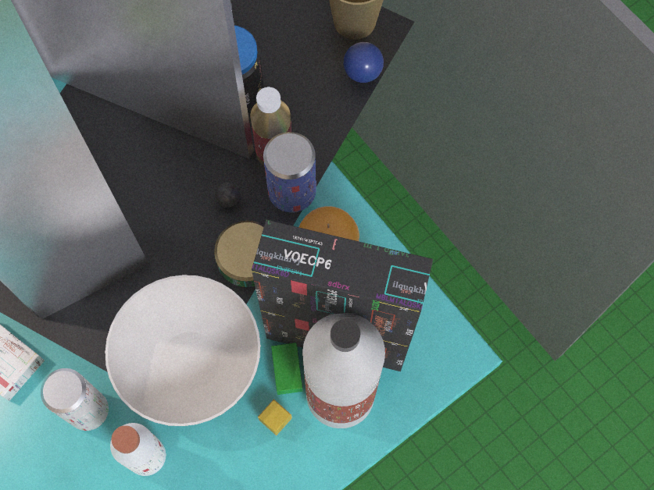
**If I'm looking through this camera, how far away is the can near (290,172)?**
Roughly 1.24m

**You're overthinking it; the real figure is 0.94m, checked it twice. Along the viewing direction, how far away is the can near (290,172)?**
0.94m

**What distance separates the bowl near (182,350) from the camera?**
Roughly 0.97m

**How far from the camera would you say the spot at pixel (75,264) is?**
Roughly 0.91m

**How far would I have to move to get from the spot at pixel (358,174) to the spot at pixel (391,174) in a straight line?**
Roughly 0.06m

